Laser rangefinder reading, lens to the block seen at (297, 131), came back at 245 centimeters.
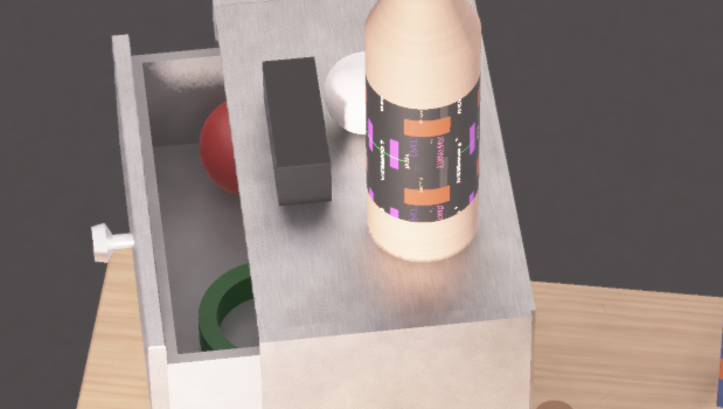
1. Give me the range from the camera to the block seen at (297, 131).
245 centimeters
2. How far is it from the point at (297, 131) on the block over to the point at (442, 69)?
approximately 16 centimeters
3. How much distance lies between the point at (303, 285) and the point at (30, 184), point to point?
approximately 130 centimeters
